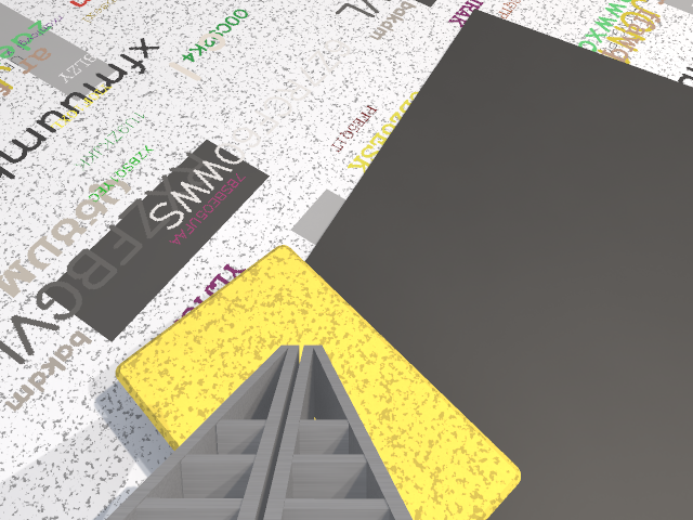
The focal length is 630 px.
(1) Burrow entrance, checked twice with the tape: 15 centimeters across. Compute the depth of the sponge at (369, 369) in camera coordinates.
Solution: The sponge at (369, 369) sits 19.8 centimeters from the camera.
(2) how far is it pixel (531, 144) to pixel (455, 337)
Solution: Between pixel (531, 144) and pixel (455, 337), the distance is 10.5 centimeters.
